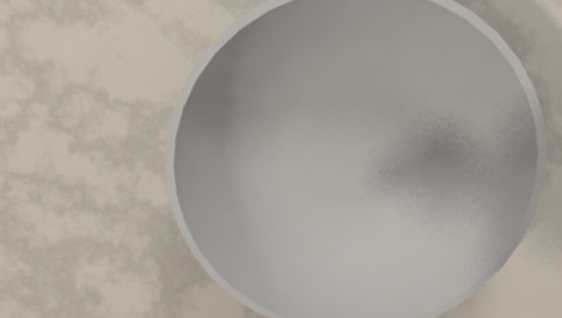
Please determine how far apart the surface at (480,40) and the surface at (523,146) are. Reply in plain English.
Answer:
Straight-line distance, the surface at (480,40) to the surface at (523,146): 0.043 m.
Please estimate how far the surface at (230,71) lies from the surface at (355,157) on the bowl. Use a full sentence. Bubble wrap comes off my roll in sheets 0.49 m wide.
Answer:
The Euclidean distance from the surface at (355,157) on the bowl to the surface at (230,71) measures 0.065 m.
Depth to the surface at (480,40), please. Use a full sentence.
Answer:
The surface at (480,40) is at a depth of 0.21 m.
